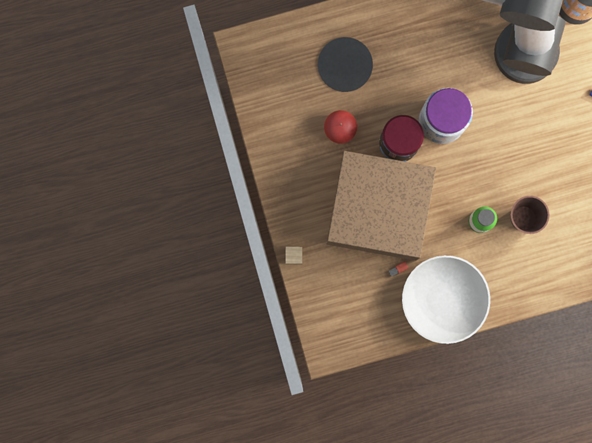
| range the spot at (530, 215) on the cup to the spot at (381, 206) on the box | 0.3 metres |
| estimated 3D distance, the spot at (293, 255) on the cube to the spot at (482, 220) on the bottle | 0.35 metres |
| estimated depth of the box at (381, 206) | 2.67 metres |
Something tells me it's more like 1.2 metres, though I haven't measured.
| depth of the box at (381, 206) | 2.67 metres |
